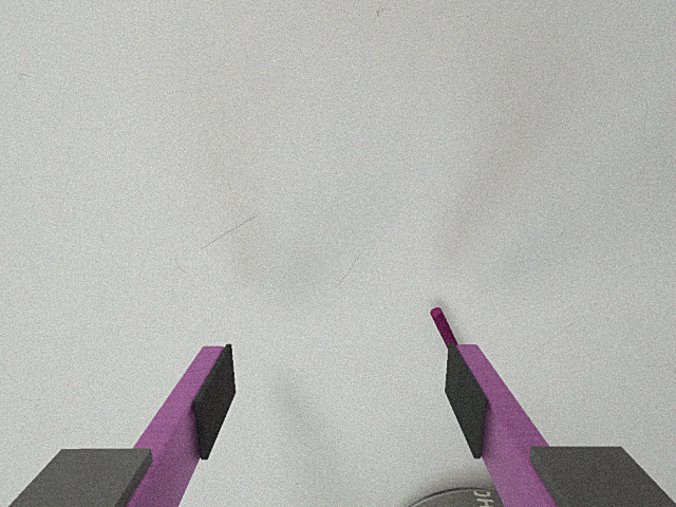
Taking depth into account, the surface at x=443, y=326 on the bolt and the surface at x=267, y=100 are 108 mm apart.
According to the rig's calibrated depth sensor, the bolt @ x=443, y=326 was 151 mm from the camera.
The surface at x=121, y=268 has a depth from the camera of 140 mm.
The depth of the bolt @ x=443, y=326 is 151 mm.
